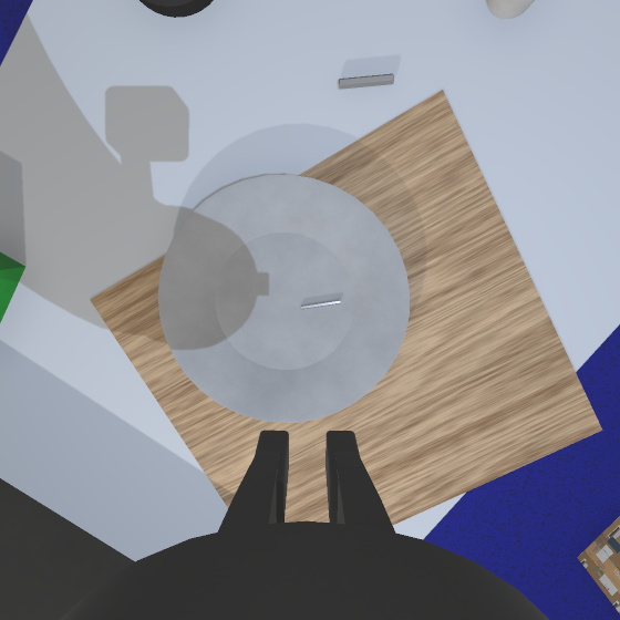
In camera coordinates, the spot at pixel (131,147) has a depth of 14.6 inches.
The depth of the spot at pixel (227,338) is 15.7 inches.
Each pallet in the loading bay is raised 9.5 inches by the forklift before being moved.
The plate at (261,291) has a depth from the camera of 15.3 inches.
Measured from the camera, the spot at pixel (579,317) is 15.2 inches away.
